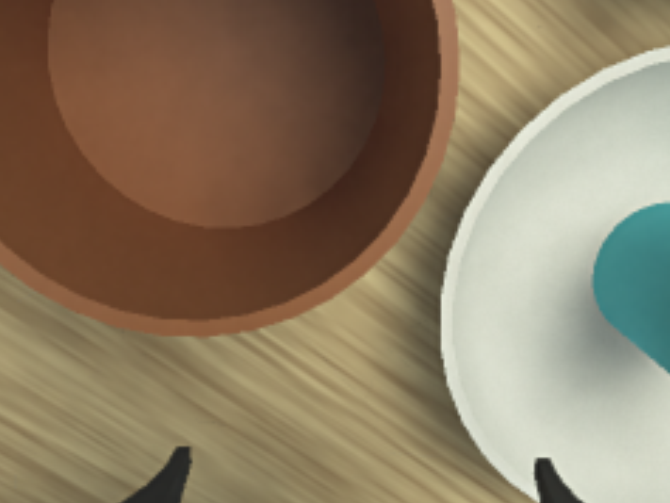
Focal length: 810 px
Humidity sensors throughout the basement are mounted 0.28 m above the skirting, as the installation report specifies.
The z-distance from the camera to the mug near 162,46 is 0.198 m.
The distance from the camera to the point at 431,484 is 0.235 m.
